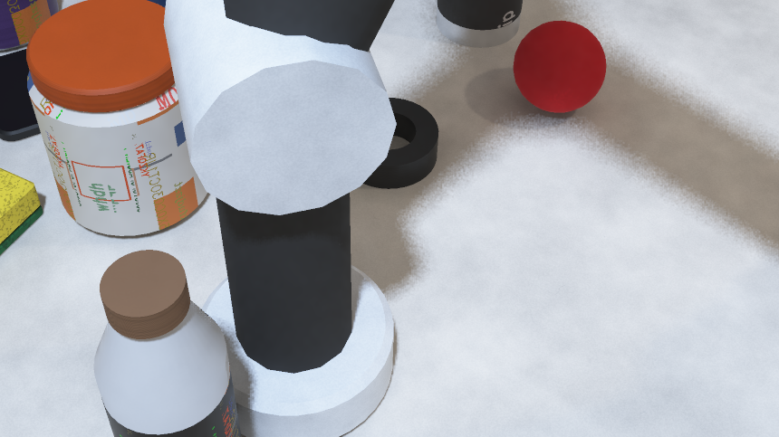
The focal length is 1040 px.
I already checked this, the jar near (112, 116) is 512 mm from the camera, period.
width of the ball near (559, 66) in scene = 54 mm
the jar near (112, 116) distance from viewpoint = 512 mm
